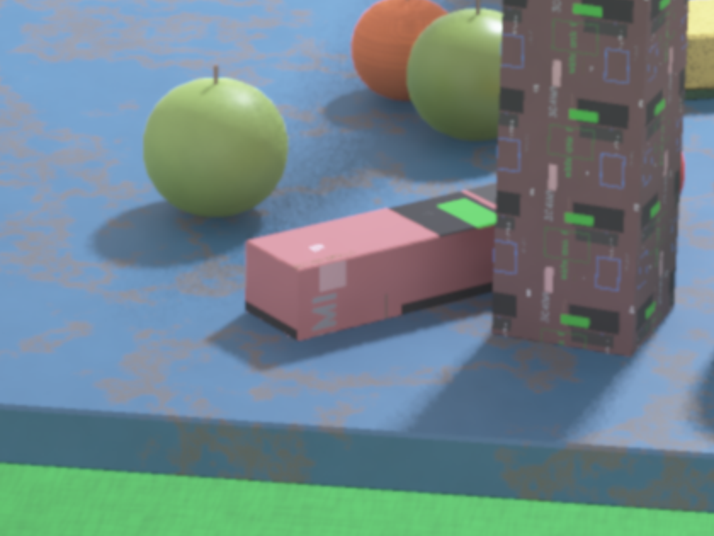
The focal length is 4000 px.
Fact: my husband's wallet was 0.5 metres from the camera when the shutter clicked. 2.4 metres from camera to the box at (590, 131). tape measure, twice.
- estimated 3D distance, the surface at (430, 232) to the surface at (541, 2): 0.2 metres
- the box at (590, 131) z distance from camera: 2.4 metres
